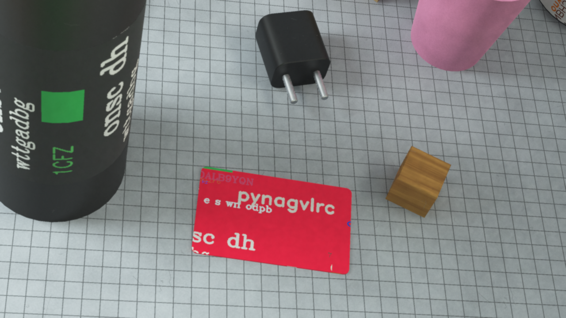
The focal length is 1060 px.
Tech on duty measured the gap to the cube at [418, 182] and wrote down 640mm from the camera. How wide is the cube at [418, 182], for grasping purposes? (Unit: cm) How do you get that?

Distance from the camera = 64.0 cm, as given
Edges: (397, 172), (439, 192)
Size in pixels = sqrt((439 - 397)**2 + (192 - 172)**2) = 47 px
Real size = distance from the camera * size in pixels / focal length = 64.0 * 47 / 1060 = 2.8 cm
